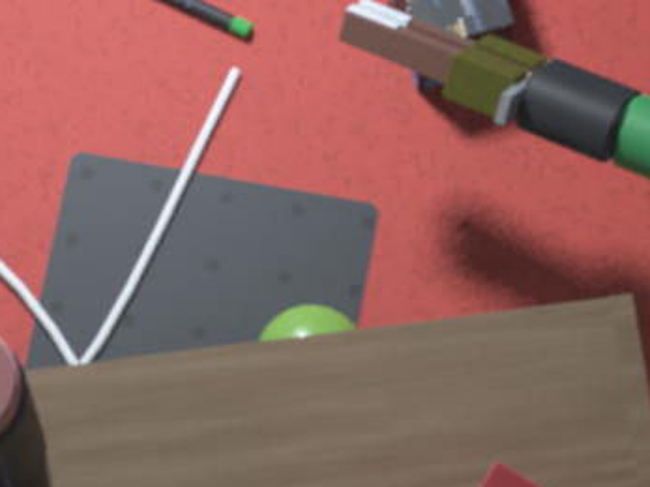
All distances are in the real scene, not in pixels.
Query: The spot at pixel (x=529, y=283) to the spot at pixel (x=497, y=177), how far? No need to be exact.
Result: About 7 cm.
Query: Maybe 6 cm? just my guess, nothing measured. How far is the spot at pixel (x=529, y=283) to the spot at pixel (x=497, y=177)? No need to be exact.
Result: About 7 cm.
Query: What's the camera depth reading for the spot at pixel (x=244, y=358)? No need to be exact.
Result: About 150 cm.
